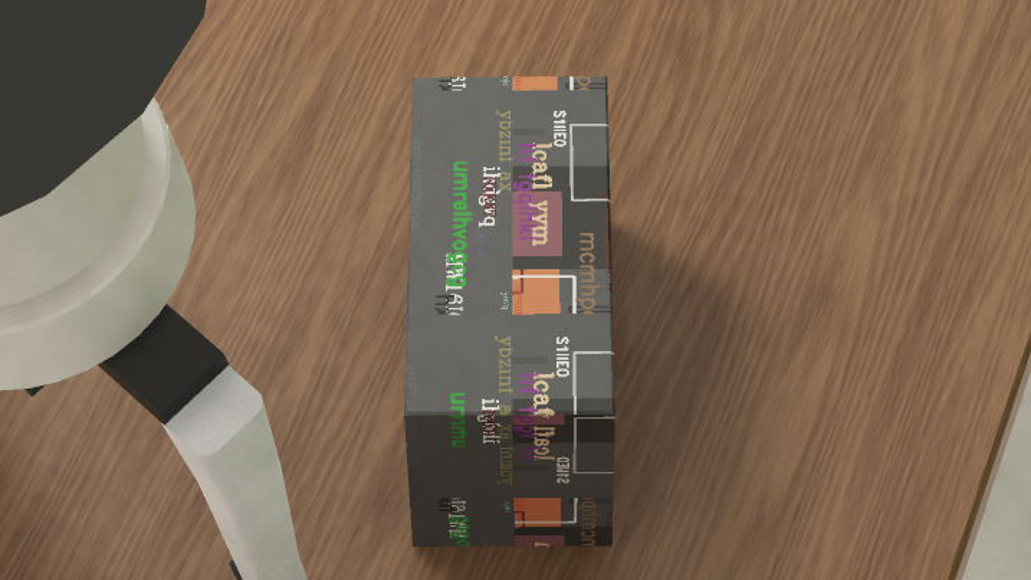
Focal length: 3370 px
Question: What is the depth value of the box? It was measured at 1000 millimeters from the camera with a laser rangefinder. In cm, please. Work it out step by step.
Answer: Distance = 100.0 cm, as given
Answer: 100.0 cm
